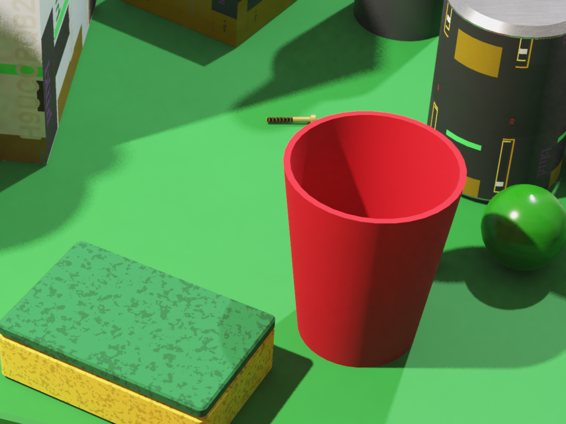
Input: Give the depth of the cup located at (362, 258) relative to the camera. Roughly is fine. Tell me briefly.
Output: 69 centimetres or so.
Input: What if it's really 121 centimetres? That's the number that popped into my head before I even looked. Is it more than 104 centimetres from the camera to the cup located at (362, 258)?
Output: No
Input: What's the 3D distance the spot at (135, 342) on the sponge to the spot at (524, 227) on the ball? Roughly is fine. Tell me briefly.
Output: Close to 20 centimetres.
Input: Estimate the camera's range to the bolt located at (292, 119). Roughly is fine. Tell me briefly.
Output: Estimated at 89 centimetres.
